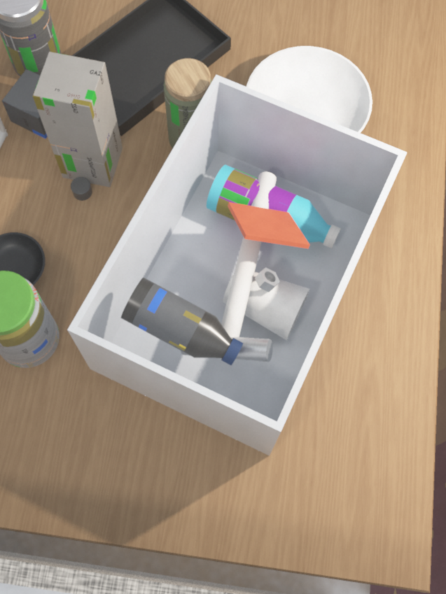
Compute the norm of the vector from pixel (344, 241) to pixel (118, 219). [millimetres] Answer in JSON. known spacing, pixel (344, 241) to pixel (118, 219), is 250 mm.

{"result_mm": 250}

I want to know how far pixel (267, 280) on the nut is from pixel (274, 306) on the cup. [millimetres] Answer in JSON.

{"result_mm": 28}

